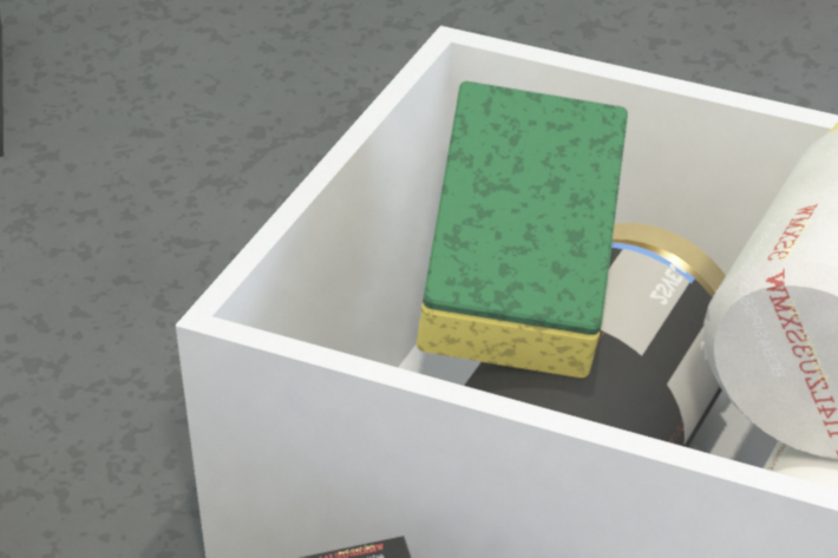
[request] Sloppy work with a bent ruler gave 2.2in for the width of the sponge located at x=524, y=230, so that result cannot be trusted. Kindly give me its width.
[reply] 2.4in
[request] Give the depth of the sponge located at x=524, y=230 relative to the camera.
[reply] 35.6in
